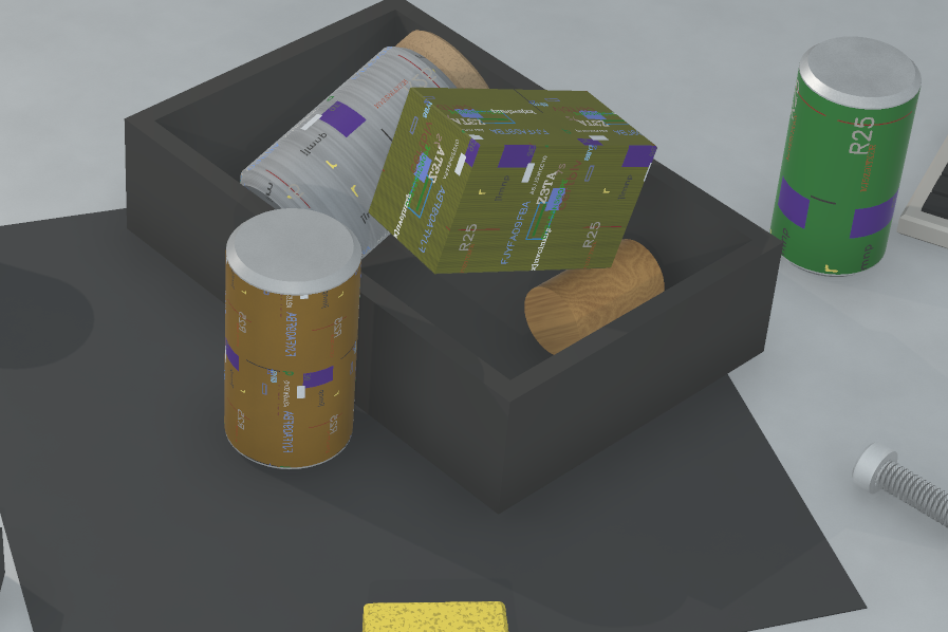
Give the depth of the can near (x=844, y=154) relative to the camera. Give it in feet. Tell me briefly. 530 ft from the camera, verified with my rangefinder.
I think there's been a mix-up: it looks like 4.7 ft, not 530 ft.
